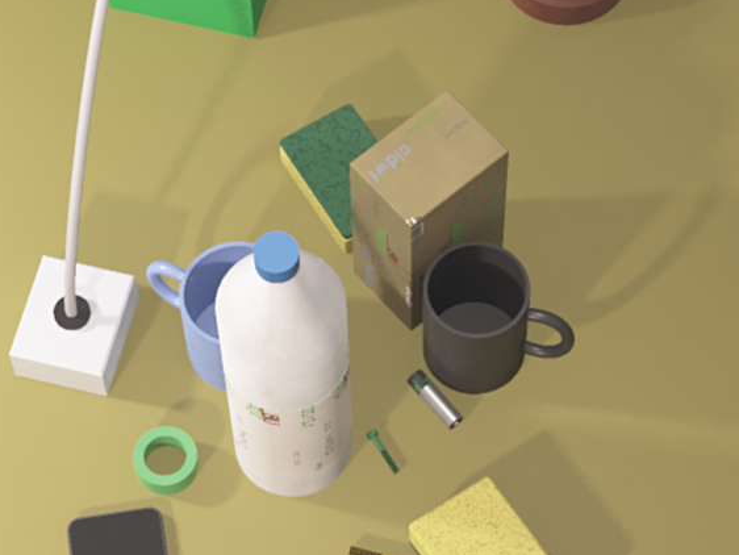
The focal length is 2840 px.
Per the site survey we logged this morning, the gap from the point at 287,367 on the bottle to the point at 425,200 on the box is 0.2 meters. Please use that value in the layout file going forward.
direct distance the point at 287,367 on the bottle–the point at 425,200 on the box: 0.2 meters
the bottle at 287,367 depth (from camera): 2.01 meters
